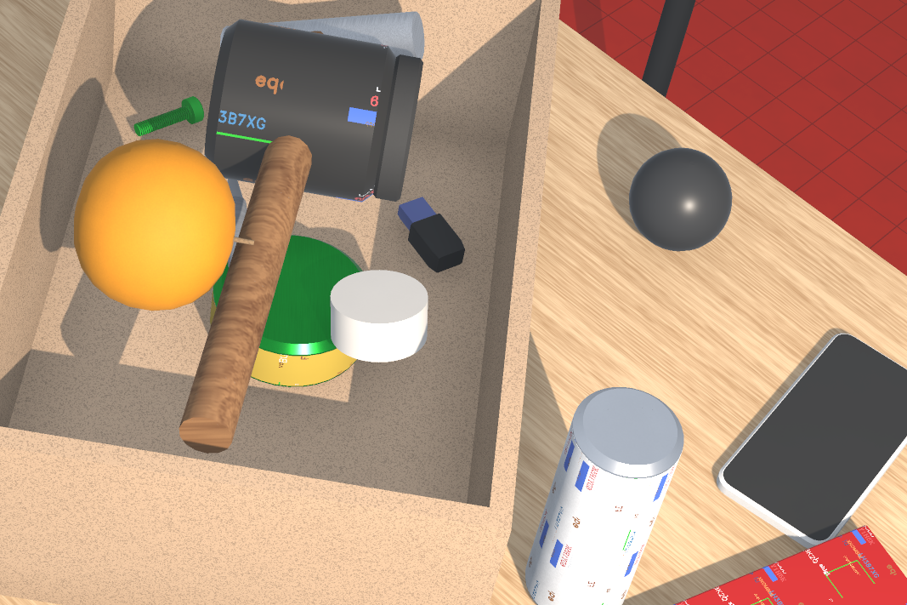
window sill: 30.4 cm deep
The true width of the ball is 5.9 cm.
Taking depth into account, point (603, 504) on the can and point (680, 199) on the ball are 27.4 cm apart.
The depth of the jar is 109 cm.
